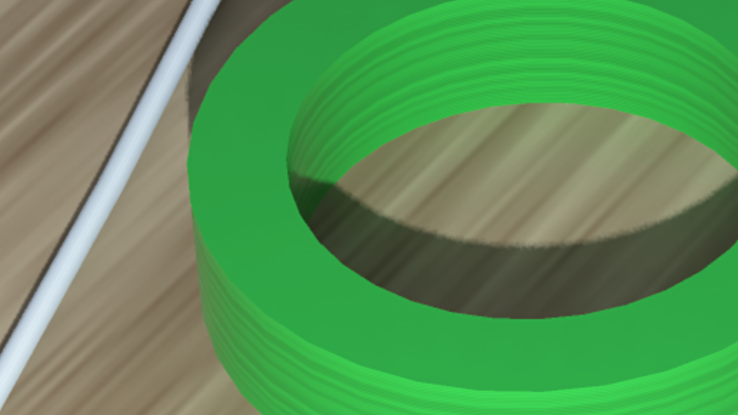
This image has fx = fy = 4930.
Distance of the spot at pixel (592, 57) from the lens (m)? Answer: Close to 0.794 meters.
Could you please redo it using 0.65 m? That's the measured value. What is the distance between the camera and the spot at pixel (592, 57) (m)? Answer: That's 0.65 meters.
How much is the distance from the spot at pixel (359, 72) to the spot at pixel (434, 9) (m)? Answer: 0.013 meters
